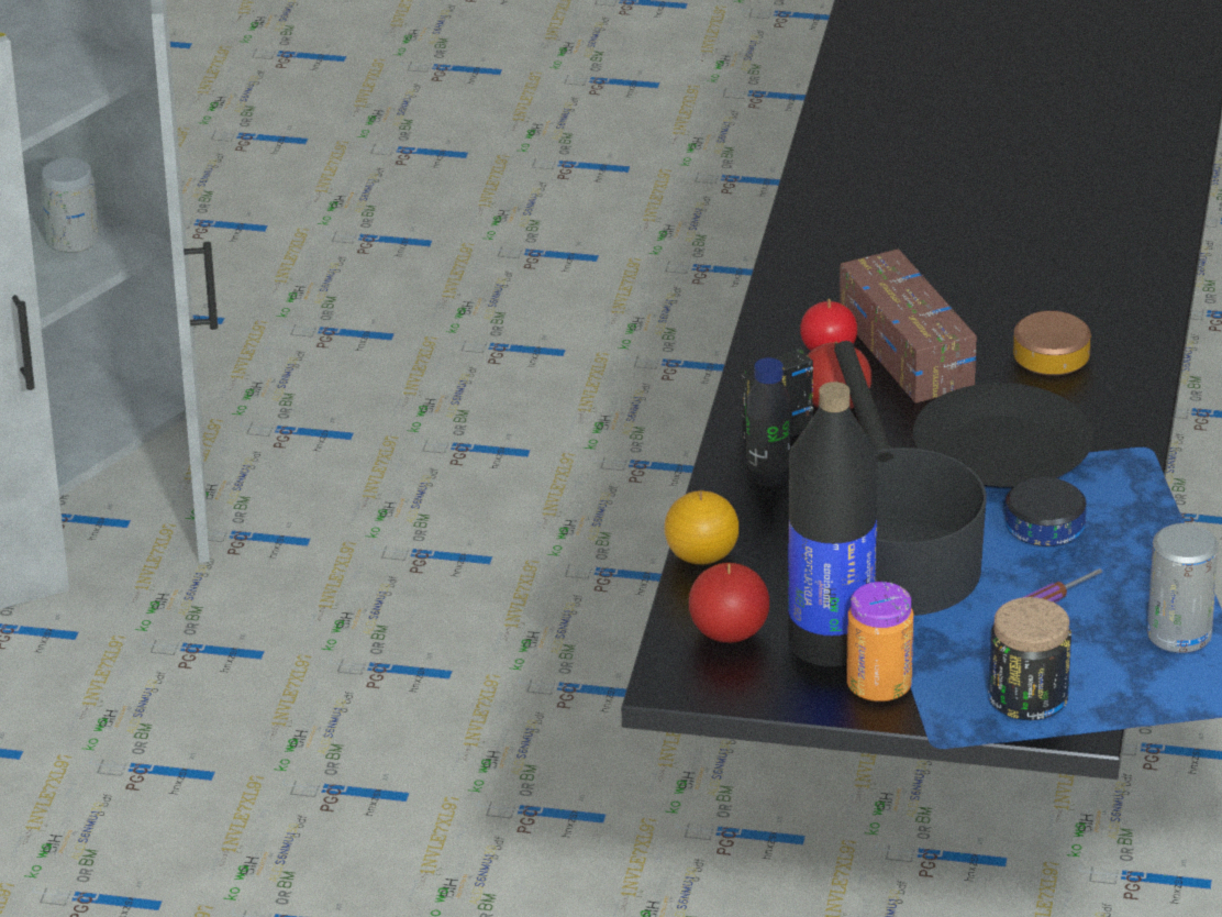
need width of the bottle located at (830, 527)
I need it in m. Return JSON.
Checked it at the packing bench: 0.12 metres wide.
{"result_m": 0.12}
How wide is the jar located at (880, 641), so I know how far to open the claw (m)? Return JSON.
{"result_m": 0.09}
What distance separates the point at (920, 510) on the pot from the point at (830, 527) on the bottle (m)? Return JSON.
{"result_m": 0.43}
